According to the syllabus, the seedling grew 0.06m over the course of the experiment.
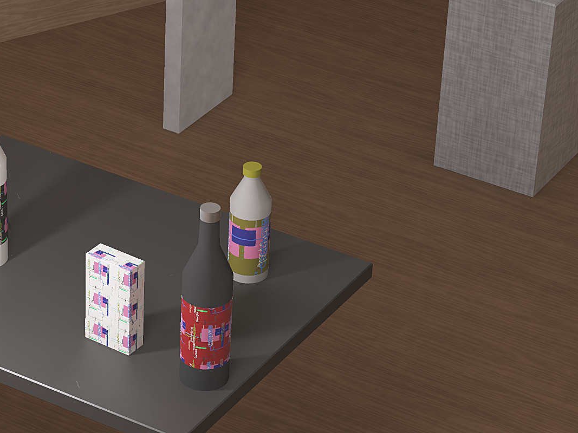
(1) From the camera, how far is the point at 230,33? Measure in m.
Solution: The scene depth at the point at 230,33 is 5.82m.
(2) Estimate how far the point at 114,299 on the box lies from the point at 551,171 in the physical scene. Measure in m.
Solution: A straight line from the point at 114,299 on the box to the point at 551,171 would be 2.27m long.
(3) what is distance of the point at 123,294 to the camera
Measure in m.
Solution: The range from the camera to the point at 123,294 is 3.54m.
